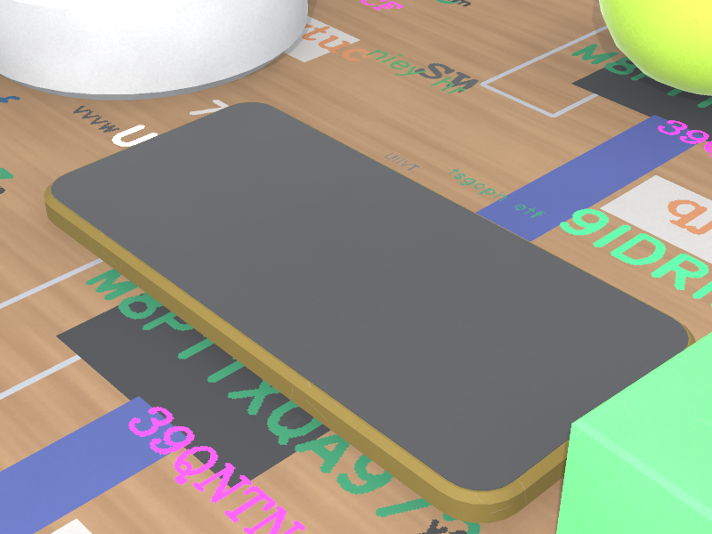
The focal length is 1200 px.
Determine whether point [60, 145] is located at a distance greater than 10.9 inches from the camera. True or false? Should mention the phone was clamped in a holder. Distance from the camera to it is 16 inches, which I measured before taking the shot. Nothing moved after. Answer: True.
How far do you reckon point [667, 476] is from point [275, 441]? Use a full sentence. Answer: Taking depth into account, point [667, 476] and point [275, 441] are 4.2 inches apart.
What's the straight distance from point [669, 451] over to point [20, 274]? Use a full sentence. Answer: From point [669, 451] to point [20, 274] it is 8 inches.
